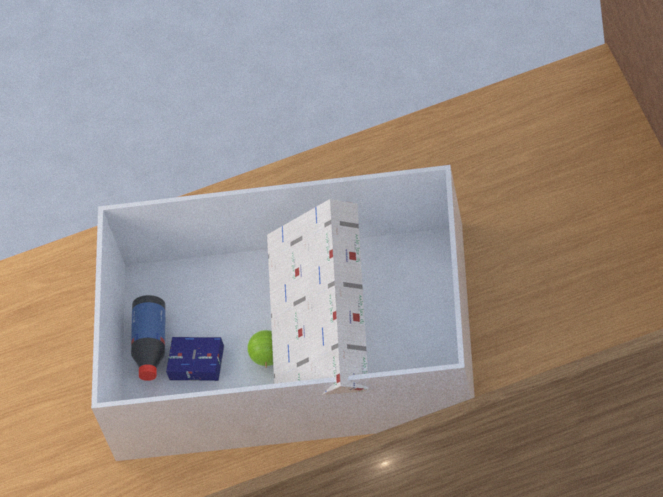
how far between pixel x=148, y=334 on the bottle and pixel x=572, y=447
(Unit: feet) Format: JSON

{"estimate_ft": 2.8}

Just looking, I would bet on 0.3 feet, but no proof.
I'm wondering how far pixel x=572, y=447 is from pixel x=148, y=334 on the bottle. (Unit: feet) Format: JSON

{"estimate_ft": 2.8}

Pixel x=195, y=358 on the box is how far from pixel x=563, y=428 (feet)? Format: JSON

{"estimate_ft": 2.6}

